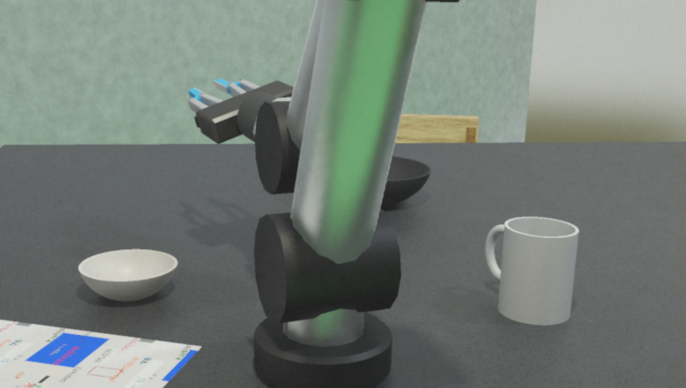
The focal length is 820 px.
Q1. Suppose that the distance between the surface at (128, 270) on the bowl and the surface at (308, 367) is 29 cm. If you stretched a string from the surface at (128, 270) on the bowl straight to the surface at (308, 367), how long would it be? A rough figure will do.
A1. 29 cm, as you mentioned.

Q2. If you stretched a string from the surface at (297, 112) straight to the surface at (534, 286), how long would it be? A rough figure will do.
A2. It comes to 26 cm.

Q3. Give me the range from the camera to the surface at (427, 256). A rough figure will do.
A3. Depth: 90 cm.

